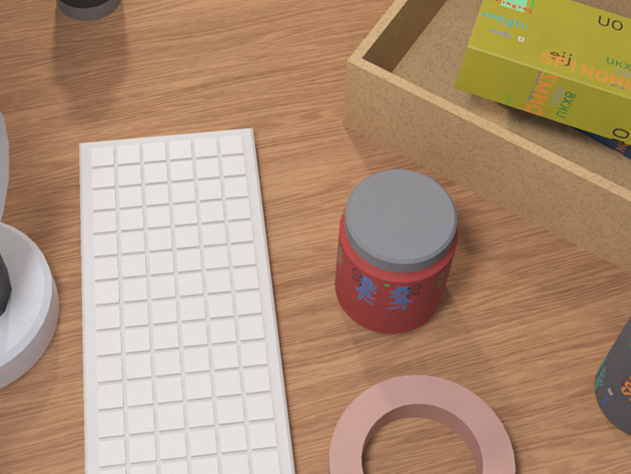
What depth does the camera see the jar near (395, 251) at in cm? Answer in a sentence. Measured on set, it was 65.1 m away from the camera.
That 65.1 m doesn't fit this picture. I'd estimate 65.1 centimetres.
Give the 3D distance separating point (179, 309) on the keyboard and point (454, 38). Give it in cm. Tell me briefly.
32.9 centimetres
